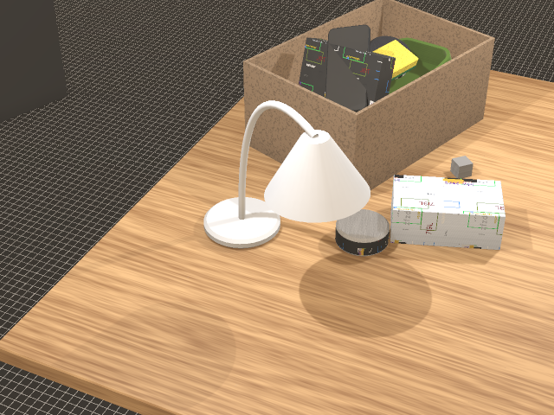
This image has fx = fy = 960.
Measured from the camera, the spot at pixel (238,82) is 3.46 m away.
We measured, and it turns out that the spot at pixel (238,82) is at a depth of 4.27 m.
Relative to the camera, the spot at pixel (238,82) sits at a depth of 4.27 m.
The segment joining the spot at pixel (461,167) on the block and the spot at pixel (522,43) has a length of 2.72 m.
